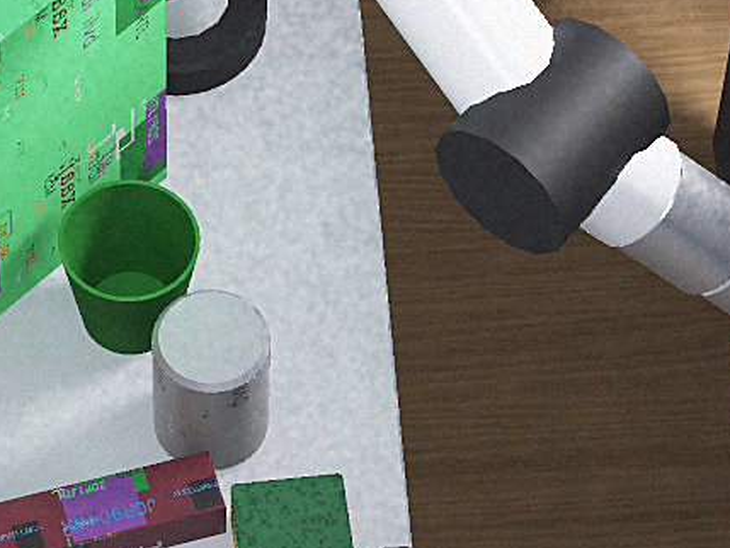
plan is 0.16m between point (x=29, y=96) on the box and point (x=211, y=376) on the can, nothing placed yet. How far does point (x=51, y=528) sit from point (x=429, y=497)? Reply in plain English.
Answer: The segment joining point (x=429, y=497) and point (x=51, y=528) has a length of 0.93m.
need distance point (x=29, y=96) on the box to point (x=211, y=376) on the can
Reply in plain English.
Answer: From point (x=29, y=96) on the box to point (x=211, y=376) on the can it is 0.21m.
